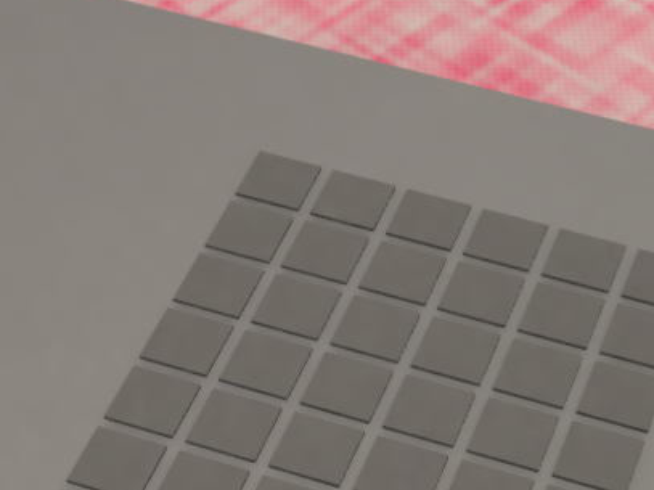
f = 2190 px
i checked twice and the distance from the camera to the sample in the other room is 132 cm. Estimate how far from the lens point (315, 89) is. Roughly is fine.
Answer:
55 cm
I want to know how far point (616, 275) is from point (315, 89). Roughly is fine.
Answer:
10 cm
